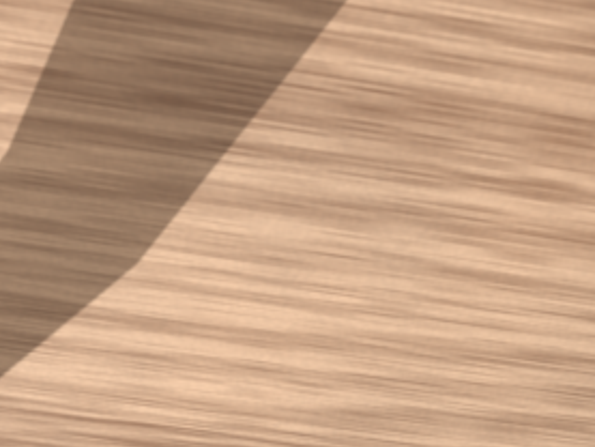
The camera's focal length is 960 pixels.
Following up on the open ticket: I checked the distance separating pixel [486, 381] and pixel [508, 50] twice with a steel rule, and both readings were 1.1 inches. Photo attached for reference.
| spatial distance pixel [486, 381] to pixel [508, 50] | 1.1 inches |
